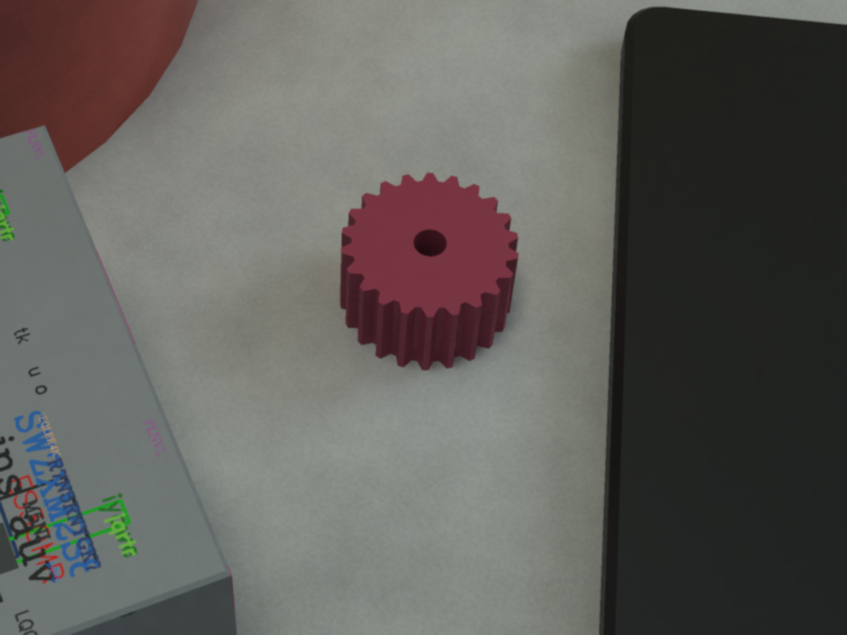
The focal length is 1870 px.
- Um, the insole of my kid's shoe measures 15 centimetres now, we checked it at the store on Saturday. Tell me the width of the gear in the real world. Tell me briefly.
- roughly 3.7 centimetres
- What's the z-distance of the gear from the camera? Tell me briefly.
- 39.1 centimetres, roughly.
